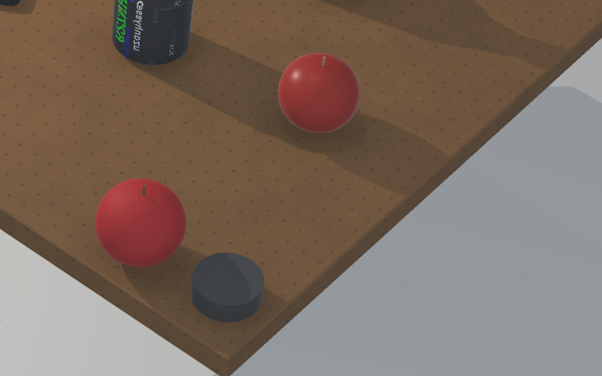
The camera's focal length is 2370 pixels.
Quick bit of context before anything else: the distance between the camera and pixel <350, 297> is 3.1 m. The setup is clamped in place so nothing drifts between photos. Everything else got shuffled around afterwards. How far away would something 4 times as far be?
12.4 m
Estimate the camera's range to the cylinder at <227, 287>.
2.08 m
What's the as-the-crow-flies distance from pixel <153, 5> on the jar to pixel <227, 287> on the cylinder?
0.32 m
